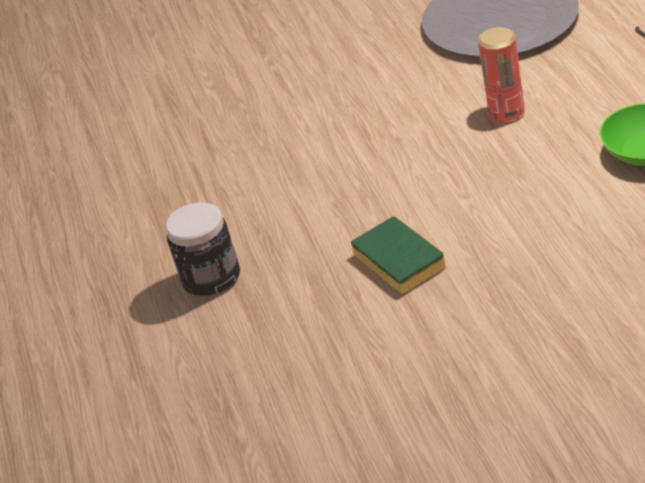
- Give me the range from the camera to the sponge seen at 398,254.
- ~1.79 meters
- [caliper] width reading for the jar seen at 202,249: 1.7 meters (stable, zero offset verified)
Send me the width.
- That 1.7 meters doesn't fit this picture. I'd estimate 0.08 meters.
